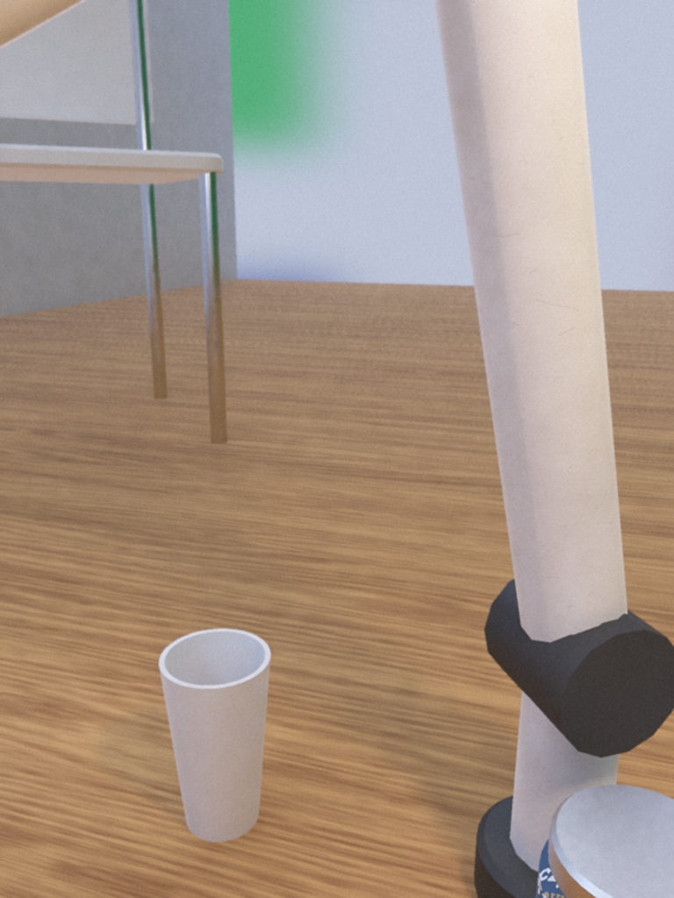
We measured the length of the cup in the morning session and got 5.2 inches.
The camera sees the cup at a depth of 18.2 inches.
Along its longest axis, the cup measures 5.2 inches.
